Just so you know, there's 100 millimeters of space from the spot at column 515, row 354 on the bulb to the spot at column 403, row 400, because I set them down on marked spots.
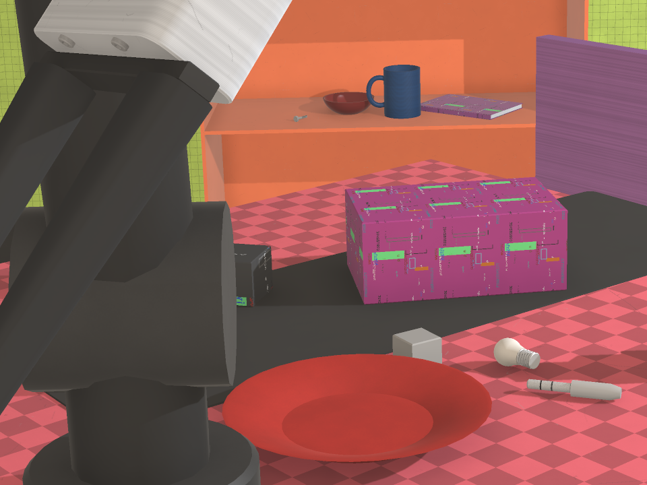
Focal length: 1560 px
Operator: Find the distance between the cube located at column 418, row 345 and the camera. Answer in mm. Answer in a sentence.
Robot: The camera sees the cube located at column 418, row 345 at a depth of 1111 millimeters.
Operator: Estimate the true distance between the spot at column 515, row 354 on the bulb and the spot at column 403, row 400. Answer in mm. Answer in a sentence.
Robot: From the spot at column 515, row 354 on the bulb to the spot at column 403, row 400 it is 100 millimeters.
